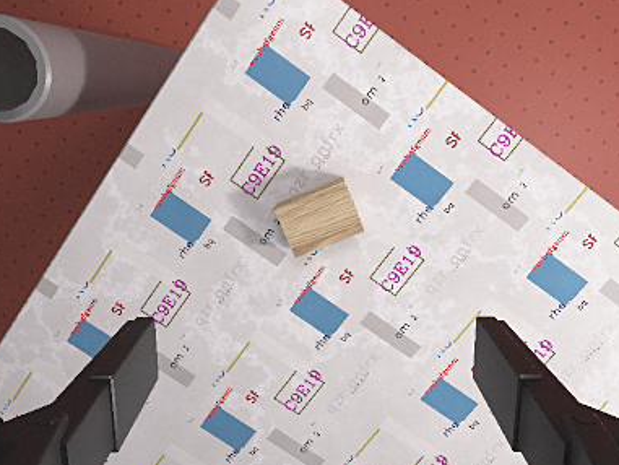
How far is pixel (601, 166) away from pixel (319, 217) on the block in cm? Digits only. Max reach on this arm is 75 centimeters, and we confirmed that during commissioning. 86.3
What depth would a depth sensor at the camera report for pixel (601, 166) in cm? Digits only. 108.5
